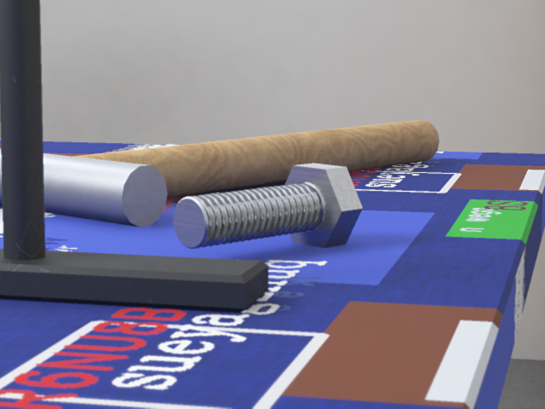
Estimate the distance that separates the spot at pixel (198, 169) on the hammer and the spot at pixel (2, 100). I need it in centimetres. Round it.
24 cm

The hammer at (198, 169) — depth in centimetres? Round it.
69 cm

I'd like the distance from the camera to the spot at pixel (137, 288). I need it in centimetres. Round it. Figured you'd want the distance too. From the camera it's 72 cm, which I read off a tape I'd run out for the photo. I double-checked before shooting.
72 cm

